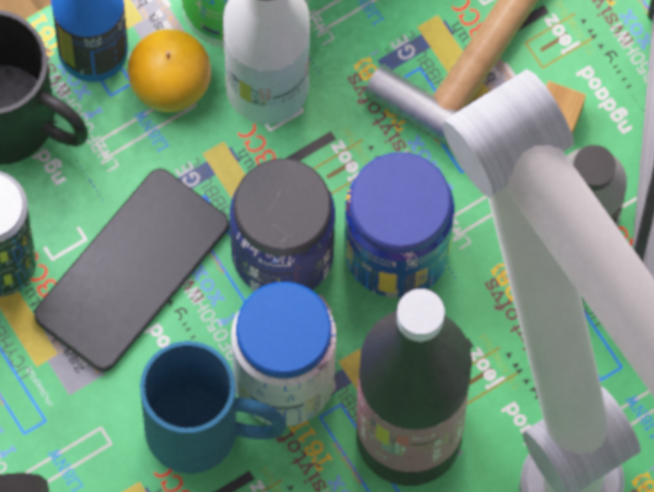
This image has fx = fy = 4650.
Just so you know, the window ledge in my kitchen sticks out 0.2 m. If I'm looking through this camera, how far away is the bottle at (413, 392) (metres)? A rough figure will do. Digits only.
3.1

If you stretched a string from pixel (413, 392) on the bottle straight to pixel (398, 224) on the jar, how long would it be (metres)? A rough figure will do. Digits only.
0.2

